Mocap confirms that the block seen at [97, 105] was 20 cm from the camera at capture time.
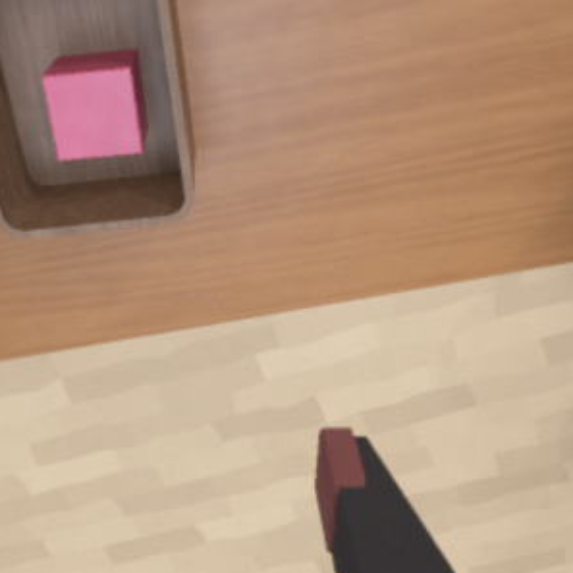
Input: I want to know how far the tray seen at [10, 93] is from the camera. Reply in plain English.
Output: 22 cm from the camera.
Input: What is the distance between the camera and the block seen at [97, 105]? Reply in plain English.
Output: No need to estimate: it's 20 cm.
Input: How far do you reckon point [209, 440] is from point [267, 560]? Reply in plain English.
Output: I get 8 cm.
